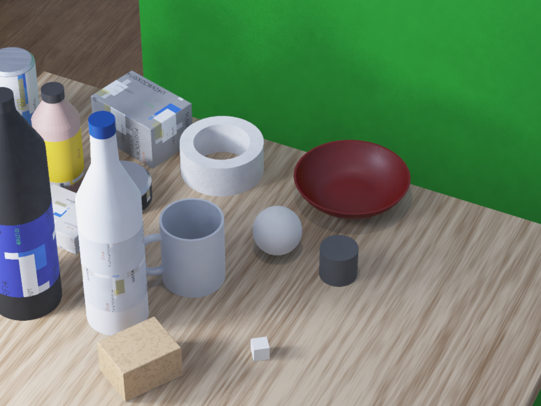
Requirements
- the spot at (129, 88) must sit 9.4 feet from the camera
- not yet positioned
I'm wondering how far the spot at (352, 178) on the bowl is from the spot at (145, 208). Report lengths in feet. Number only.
0.9
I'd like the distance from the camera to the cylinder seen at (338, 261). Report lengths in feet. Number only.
6.5
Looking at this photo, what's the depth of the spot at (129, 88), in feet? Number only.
7.3
